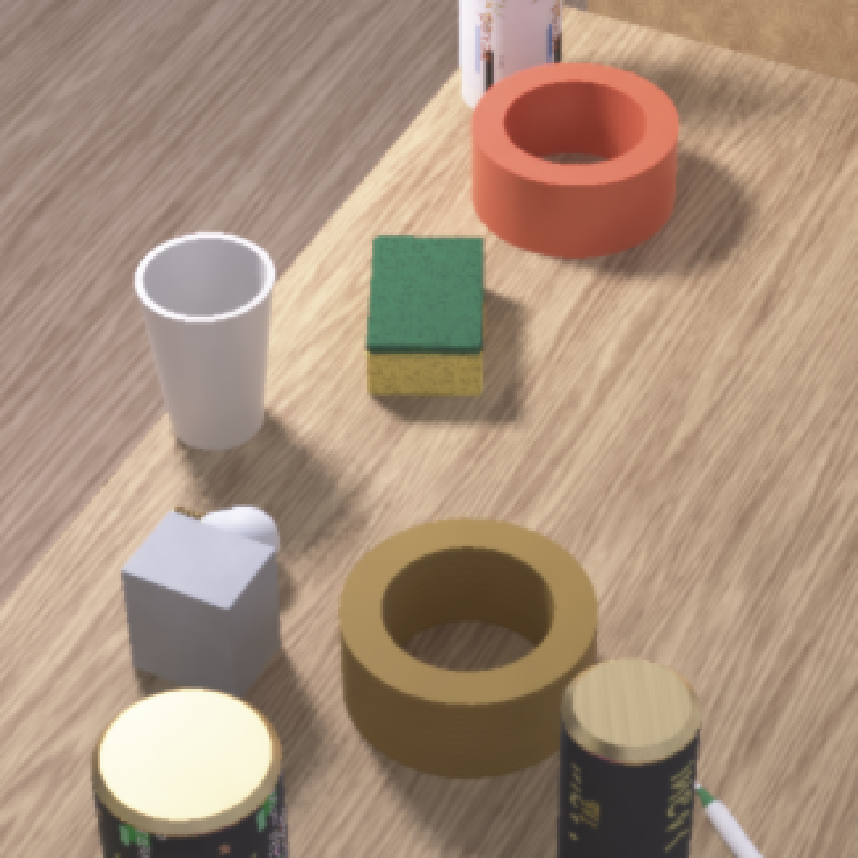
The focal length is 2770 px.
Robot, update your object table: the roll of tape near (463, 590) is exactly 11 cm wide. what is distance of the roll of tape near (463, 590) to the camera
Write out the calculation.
Physical size = 11.0 cm (your figure)
Edge pixels: (341, 648), (595, 648)
Size in pixels = 595 − 341 = 254 px
Distance = focal length × physical size / size in pixels = 2770 × 11.0 / 254 = 120.0 cm
